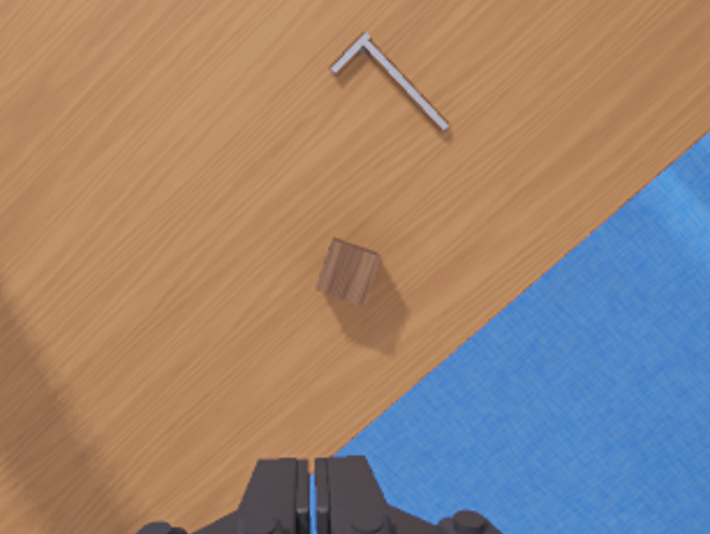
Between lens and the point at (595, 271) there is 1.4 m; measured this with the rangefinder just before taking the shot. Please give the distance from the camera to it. It's 1.4 m away.
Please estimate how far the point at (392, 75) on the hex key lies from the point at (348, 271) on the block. Straight line: 0.142 m.
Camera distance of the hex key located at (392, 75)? The camera is 0.417 m from the hex key located at (392, 75).
